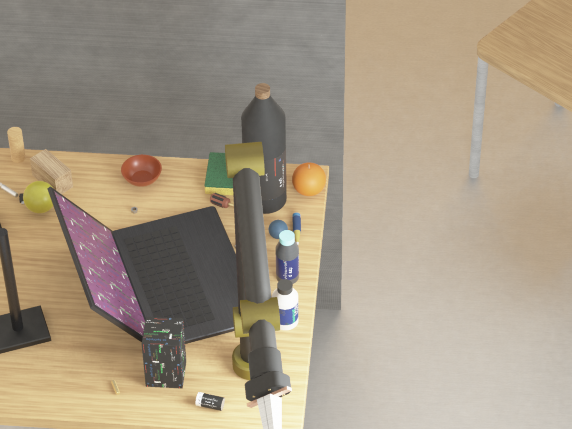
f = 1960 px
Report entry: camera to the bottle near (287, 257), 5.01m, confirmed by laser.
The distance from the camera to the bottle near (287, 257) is 5.01m.
